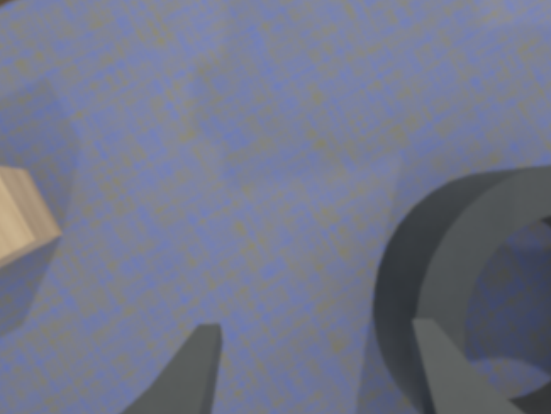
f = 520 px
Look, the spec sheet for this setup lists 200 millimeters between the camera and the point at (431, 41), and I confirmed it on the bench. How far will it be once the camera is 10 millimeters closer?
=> It works out to 190 millimeters.
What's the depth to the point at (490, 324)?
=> That's 204 millimeters.
